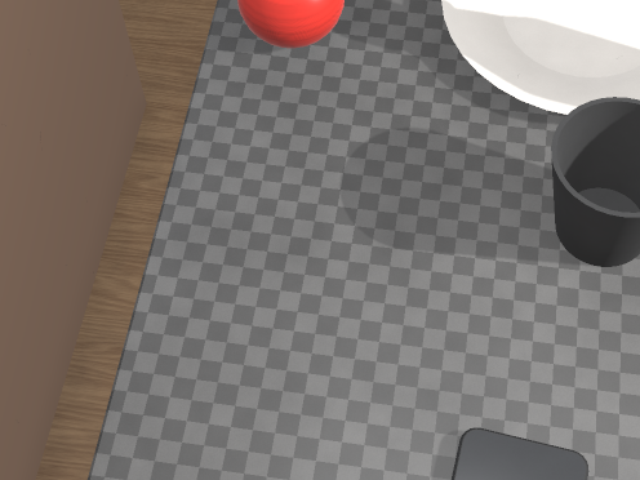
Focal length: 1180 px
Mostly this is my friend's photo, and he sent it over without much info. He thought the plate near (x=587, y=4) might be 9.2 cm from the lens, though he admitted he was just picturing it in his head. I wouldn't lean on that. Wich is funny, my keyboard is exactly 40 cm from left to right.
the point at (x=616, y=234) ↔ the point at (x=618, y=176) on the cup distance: 7.1 cm
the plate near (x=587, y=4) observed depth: 78.6 cm
